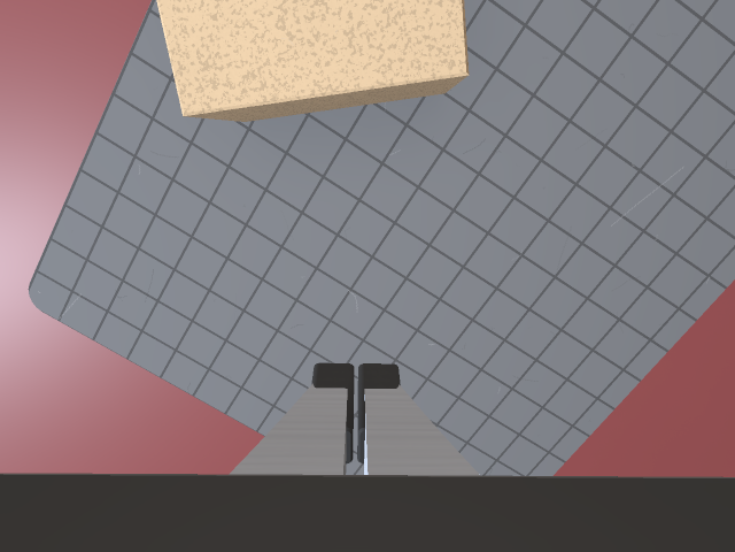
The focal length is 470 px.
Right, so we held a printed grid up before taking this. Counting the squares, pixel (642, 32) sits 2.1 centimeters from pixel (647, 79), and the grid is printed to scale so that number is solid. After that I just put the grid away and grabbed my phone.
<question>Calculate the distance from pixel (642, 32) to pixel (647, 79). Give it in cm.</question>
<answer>2.1 centimeters</answer>
